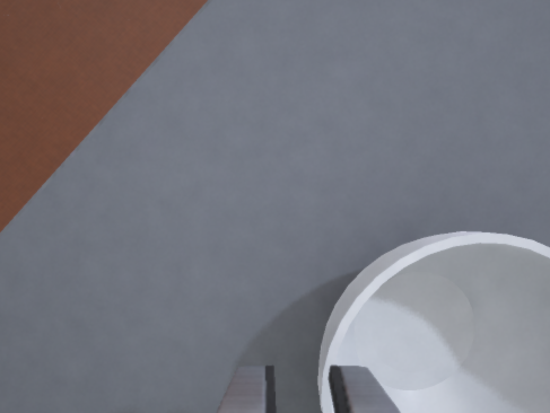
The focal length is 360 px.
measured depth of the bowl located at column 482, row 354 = 16 cm
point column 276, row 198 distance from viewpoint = 15.2 cm
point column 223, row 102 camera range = 14.6 cm
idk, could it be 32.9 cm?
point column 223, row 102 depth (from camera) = 14.6 cm
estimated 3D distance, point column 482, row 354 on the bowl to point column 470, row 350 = 0.5 cm
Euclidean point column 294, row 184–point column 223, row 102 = 4.4 cm
